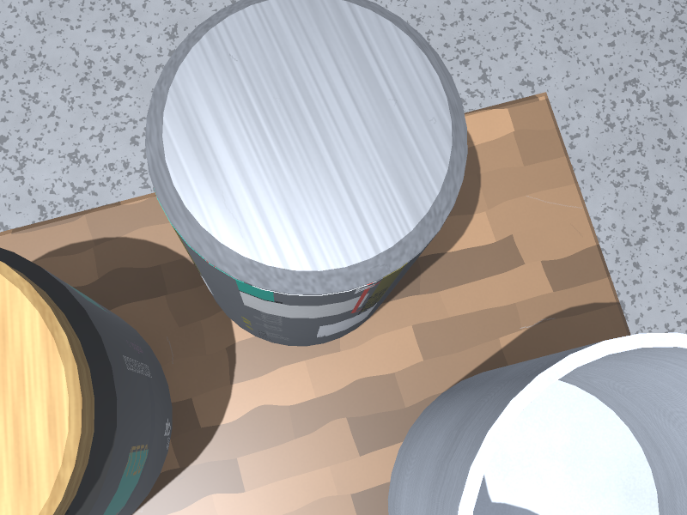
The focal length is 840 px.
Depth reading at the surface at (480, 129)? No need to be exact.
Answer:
30 centimeters
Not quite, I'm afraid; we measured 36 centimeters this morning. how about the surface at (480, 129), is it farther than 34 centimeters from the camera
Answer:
yes
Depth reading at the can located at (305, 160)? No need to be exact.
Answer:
20 centimeters
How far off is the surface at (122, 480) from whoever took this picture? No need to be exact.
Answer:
24 centimeters
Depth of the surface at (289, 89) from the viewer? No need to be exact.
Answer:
20 centimeters
